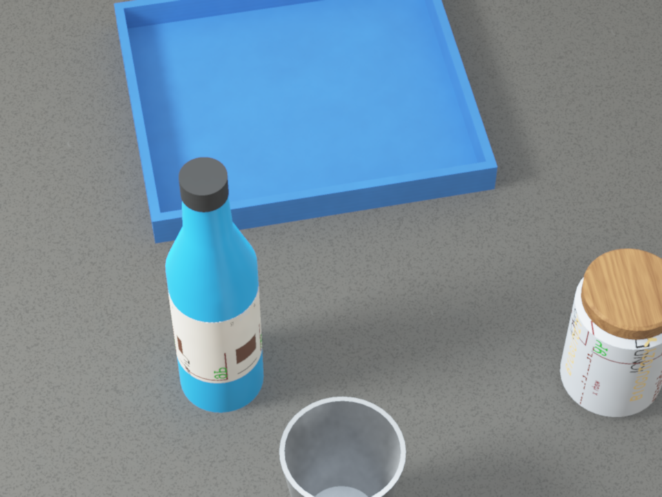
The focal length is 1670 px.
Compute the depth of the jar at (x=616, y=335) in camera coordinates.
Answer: roughly 110.4 centimeters
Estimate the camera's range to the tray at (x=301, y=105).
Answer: roughly 135.3 centimeters
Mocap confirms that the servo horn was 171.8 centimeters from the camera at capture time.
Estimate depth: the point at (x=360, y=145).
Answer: roughly 132.9 centimeters
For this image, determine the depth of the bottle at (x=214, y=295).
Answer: roughly 107.3 centimeters
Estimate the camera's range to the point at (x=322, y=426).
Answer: roughly 109.6 centimeters
